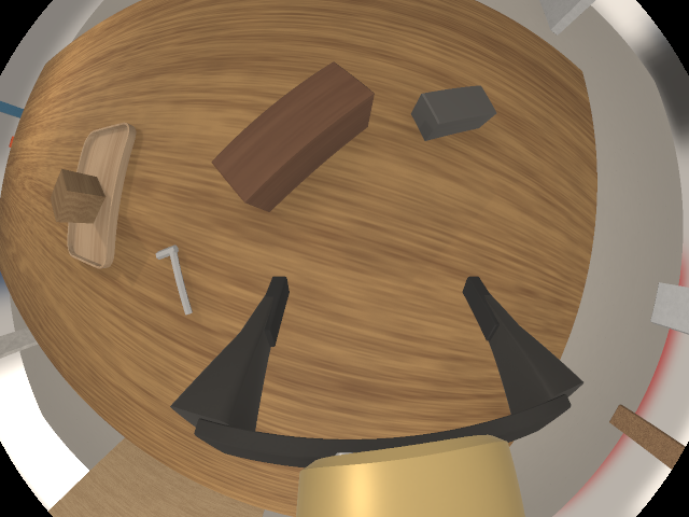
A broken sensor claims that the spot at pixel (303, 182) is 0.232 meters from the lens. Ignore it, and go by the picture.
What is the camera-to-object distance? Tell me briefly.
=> About 0.172 meters.
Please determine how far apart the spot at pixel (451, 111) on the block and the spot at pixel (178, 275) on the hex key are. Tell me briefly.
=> Approximately 0.246 meters.
